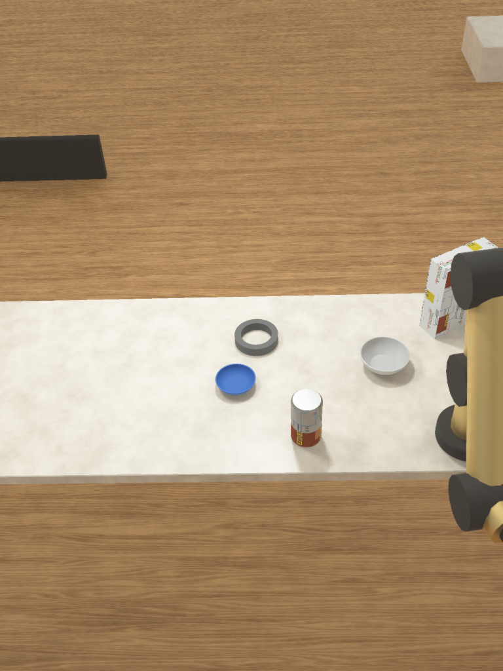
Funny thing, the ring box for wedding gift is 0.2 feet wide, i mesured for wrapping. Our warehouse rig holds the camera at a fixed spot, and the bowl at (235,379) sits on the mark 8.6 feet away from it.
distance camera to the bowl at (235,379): 8.6 feet
